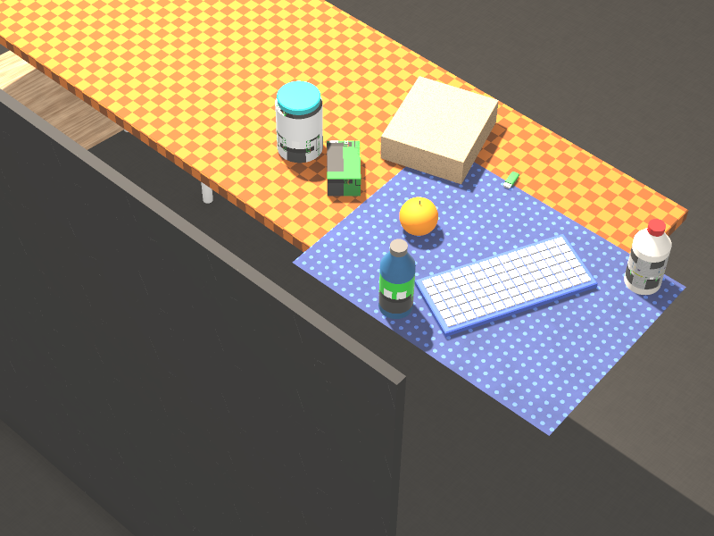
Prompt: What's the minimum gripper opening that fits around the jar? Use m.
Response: 0.09 metres

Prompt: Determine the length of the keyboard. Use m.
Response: 0.3 metres

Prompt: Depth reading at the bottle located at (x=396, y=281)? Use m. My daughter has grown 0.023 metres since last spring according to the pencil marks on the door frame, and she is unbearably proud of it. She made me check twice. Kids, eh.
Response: 2.35 metres

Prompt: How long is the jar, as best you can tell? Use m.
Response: 0.16 metres

